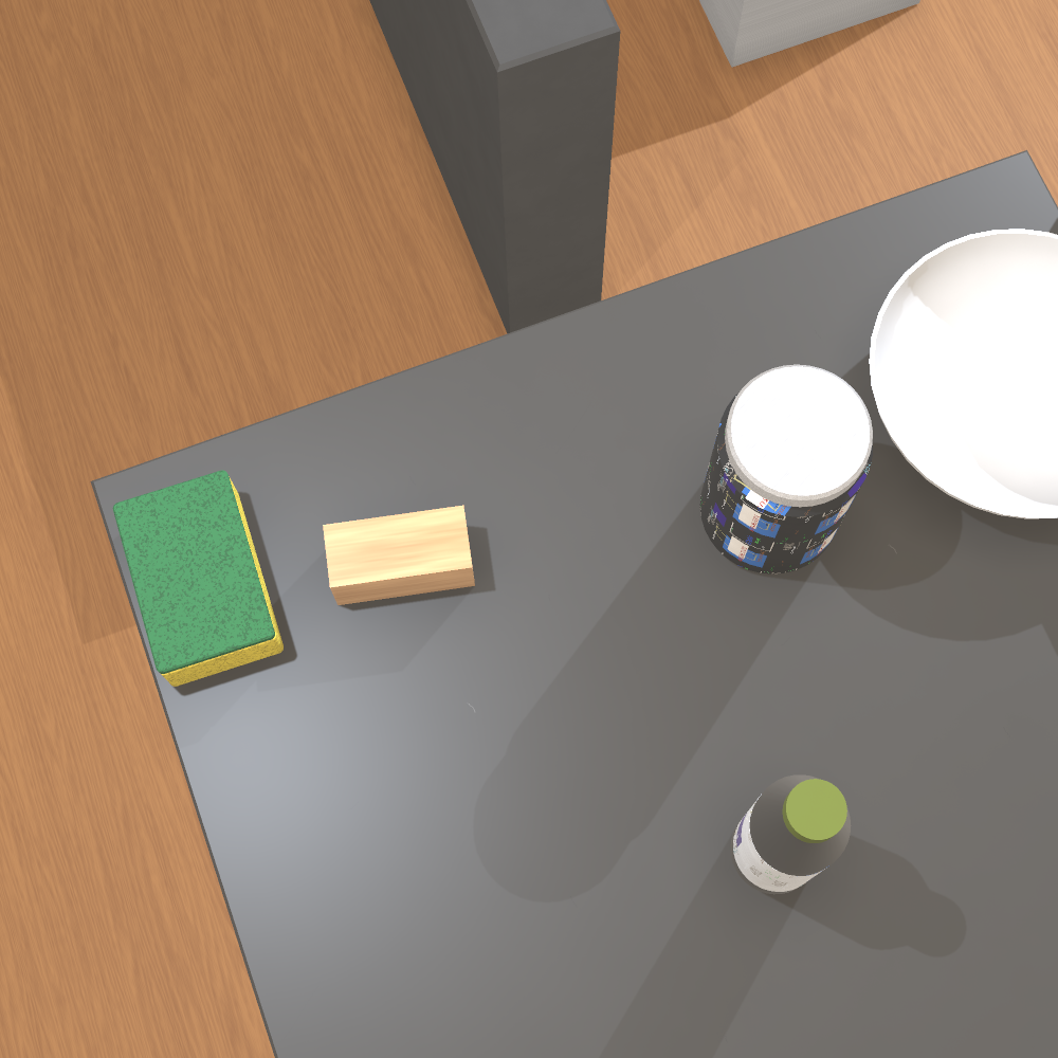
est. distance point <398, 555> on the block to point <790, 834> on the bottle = 29.3 cm.
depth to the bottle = 84.2 cm.
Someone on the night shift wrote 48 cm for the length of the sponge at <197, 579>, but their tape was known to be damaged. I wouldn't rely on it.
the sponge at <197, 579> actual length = 11.5 cm.
